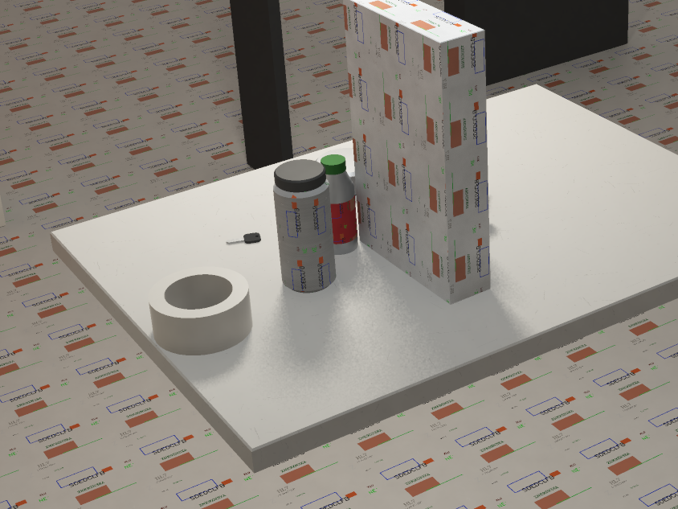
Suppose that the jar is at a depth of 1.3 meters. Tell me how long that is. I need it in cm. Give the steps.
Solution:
Depth = 130.0 cm (your figure)
Endpoints: (298, 159), (309, 292)
Apparent size = √((309 - 298)² + (292 - 159)²) = 133 px
Focal length ≈ 1450 px
Actual size = depth · apparent size / focal length = 130.0 · 133 / 1450 = 11.9 cm
